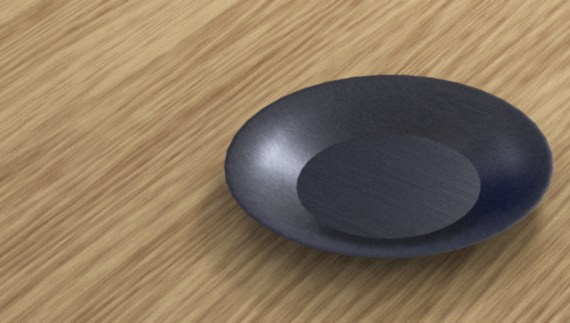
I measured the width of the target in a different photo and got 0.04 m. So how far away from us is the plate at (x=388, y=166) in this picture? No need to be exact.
~0.99 m.
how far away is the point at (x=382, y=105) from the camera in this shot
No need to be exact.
~1.02 m.
